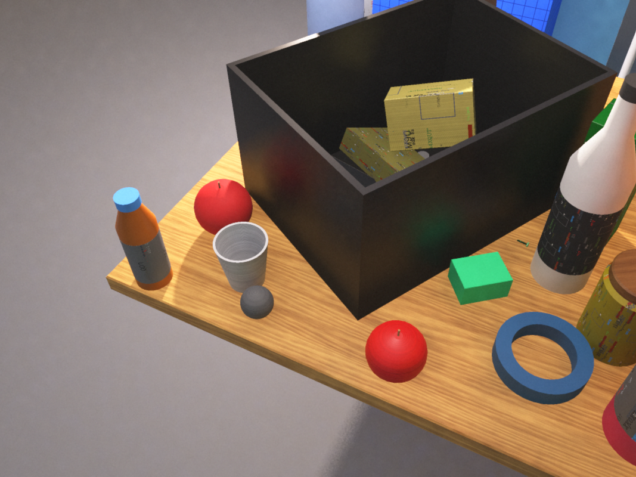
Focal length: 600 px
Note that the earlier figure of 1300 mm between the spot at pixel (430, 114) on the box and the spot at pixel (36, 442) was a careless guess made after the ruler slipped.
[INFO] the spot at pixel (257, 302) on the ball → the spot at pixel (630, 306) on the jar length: 426 mm
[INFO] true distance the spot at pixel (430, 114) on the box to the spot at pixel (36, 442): 1163 mm
